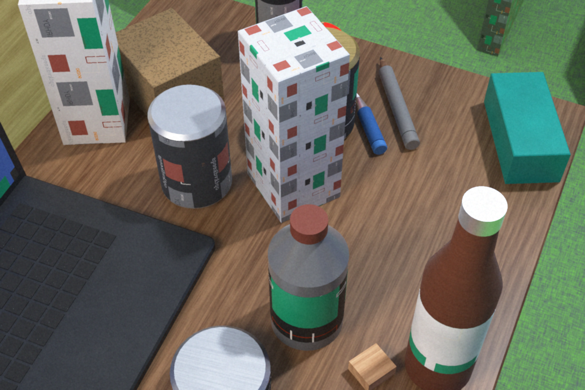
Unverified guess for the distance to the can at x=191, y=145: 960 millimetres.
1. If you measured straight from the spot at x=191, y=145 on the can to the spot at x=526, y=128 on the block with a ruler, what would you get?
346 millimetres or so.
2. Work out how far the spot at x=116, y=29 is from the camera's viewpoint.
Depth: 2463 millimetres.
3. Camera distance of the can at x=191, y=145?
The depth is 770 millimetres.
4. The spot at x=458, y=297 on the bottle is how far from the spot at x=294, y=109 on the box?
roughly 222 millimetres
